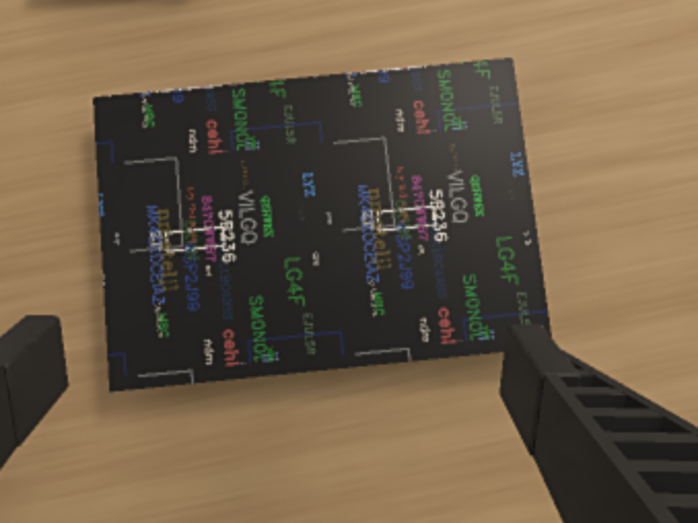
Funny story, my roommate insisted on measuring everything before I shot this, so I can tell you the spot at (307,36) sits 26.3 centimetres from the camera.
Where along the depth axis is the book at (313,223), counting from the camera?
approximately 23.1 centimetres
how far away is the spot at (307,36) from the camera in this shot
26.3 centimetres
